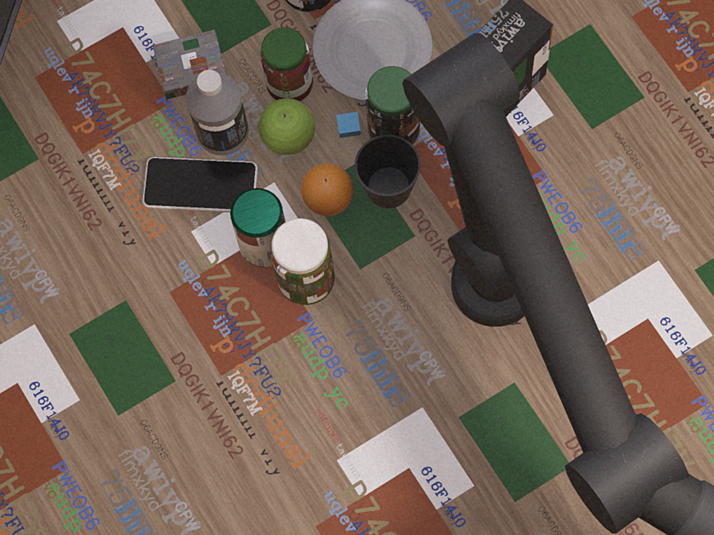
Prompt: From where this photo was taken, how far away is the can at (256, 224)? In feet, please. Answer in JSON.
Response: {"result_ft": 7.5}

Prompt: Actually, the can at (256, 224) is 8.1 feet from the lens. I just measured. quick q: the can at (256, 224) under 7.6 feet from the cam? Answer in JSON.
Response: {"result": false}

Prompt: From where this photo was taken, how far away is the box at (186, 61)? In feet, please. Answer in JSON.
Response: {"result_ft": 8.7}

